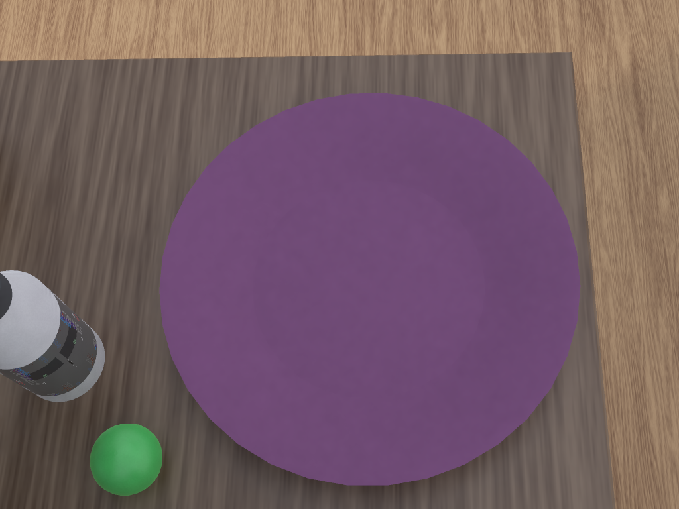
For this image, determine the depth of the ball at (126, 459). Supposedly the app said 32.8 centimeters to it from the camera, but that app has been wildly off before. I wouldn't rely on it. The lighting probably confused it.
44.8 centimeters or so.
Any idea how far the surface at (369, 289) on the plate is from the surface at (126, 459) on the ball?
Close to 17 centimeters.
